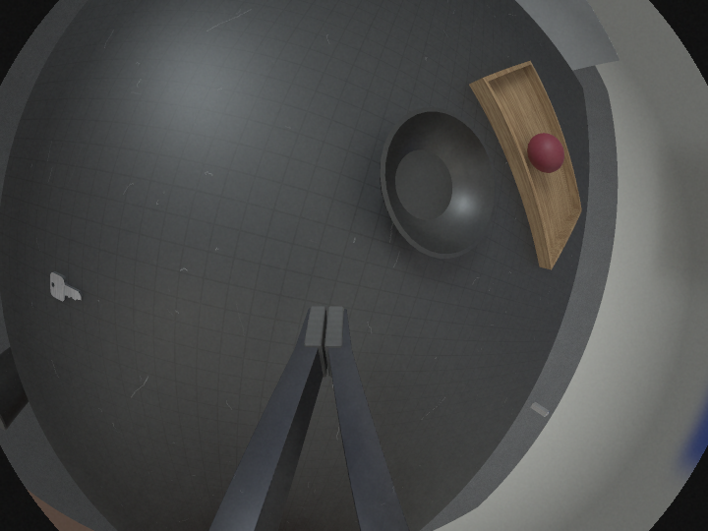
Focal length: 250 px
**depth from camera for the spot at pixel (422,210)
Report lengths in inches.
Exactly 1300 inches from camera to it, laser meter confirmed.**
It looks closer to 6.5 inches, so I'd double-check that 1300 inches.

